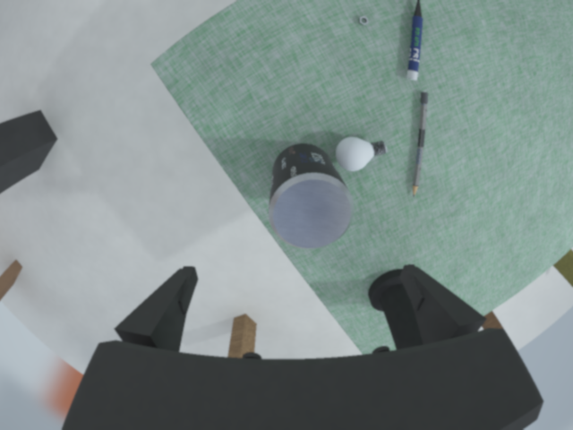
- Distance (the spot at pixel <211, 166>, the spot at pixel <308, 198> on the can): 98.5 cm.
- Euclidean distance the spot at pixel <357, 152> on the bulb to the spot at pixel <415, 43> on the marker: 15.2 cm.
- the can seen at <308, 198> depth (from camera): 20.6 cm.
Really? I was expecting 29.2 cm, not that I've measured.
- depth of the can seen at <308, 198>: 20.6 cm.
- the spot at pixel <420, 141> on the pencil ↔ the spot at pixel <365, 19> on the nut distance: 16 cm.
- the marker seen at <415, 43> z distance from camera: 22 cm.
